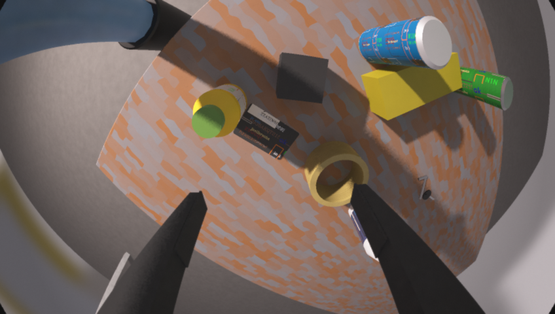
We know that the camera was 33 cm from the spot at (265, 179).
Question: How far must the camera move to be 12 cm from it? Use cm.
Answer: 21 cm

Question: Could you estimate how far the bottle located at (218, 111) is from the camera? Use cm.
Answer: Approx. 17.2 cm

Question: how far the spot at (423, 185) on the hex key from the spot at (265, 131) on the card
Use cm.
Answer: Approx. 36.9 cm

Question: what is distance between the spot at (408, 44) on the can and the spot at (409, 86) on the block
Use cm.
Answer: Approx. 10.2 cm

